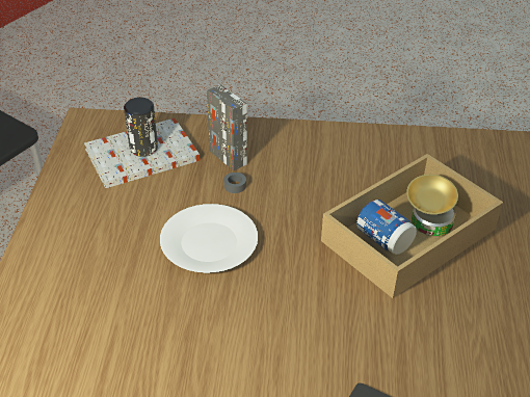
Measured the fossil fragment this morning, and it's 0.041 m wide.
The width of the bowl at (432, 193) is 0.1 m.
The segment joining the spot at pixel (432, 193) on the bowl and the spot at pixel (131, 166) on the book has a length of 0.7 m.
